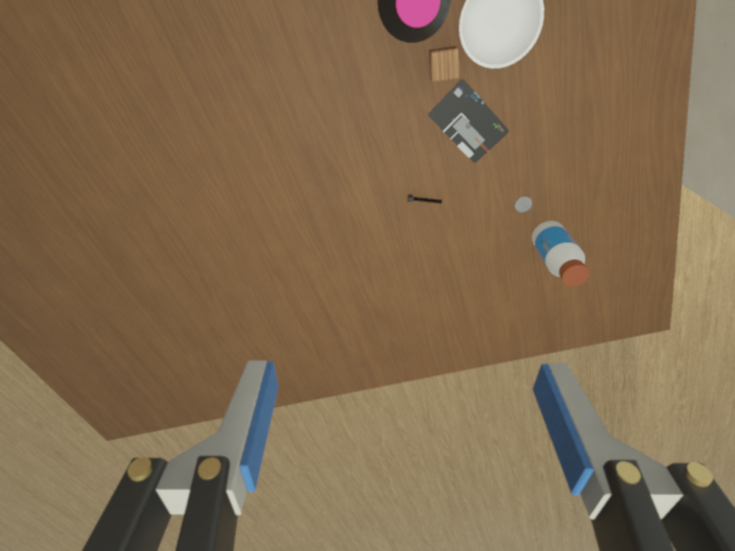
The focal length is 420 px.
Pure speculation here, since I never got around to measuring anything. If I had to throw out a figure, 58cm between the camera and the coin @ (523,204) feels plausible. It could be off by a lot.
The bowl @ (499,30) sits 44cm from the camera.
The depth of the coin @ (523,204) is 55cm.
